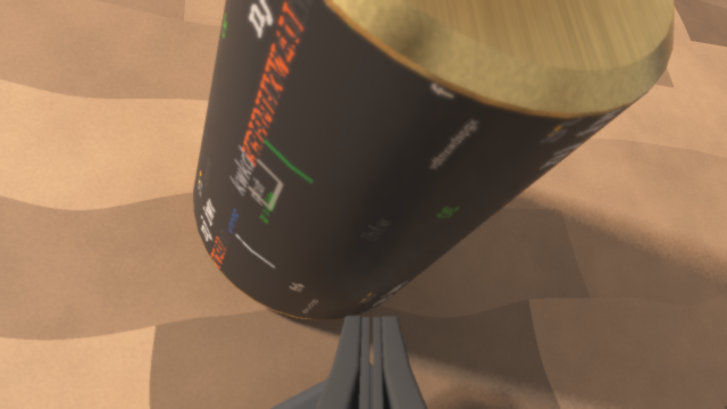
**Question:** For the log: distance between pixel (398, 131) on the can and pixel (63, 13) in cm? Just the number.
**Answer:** 15.1

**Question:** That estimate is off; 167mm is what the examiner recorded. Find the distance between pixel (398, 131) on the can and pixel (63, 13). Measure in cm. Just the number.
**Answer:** 16.7

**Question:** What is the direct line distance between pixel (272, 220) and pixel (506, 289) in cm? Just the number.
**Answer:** 11.5

